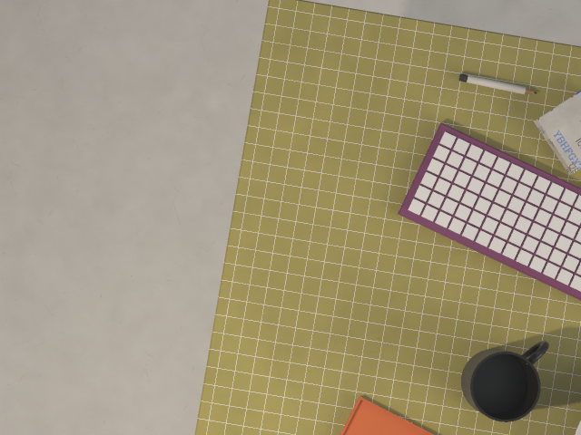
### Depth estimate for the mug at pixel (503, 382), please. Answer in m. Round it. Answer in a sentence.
The mug at pixel (503, 382) has a depth from the camera of 2 m.

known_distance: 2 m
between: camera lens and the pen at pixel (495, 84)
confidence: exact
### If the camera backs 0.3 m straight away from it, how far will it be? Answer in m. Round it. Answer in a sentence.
It works out to 2.3 m.

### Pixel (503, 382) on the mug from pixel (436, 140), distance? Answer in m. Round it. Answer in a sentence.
A string stretched from pixel (503, 382) on the mug to pixel (436, 140) would measure 0.3 m.

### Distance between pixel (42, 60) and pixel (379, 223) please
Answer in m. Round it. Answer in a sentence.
A string stretched from pixel (42, 60) to pixel (379, 223) would measure 0.9 m.

